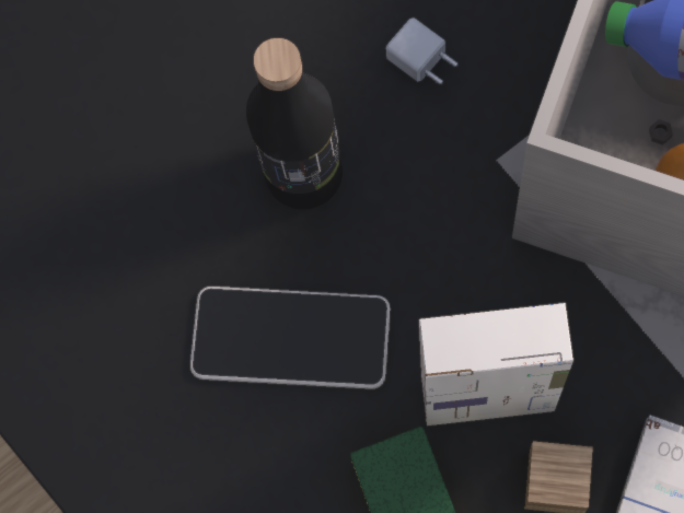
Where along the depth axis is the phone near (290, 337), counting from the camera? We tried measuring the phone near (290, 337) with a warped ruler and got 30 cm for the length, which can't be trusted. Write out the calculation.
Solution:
Physical size ≈ 14.3 cm
Opposite edges: (194, 332), (386, 343)
Size in pixels = sqrt((386 - 194)^2 + (343 - 332)^2) = 192 px
Focal length ≈ 1660 px
Distance = focal length * physical size / size in pixels = 1660 * 14.3 / 192 = 123.6 cm
